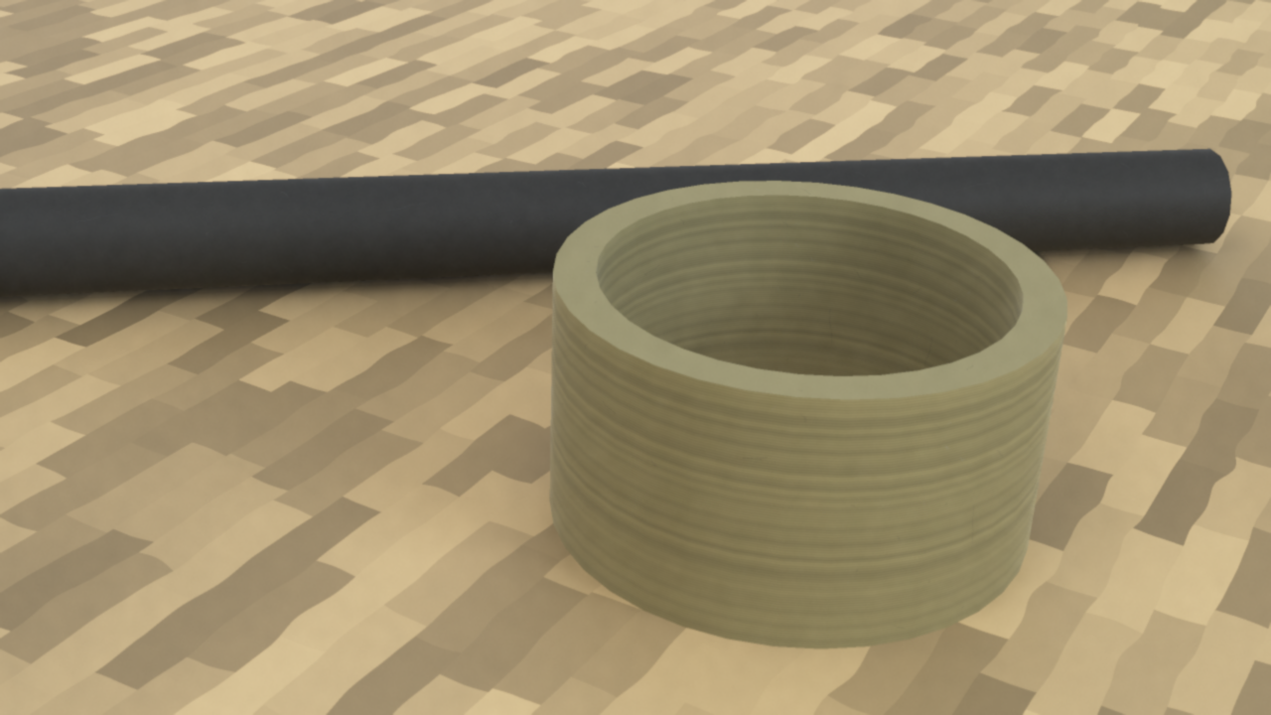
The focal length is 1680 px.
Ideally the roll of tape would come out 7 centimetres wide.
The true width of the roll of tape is 9 centimetres.
